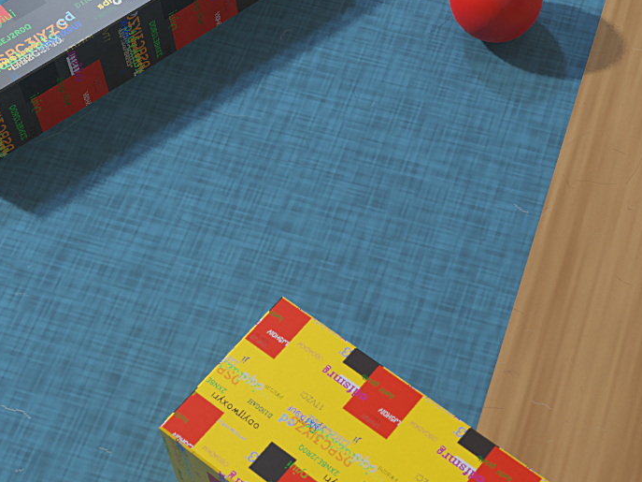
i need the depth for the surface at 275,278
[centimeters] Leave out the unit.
62.6
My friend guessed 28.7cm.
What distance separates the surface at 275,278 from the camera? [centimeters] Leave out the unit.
62.6
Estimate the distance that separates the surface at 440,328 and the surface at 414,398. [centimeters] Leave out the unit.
10.1
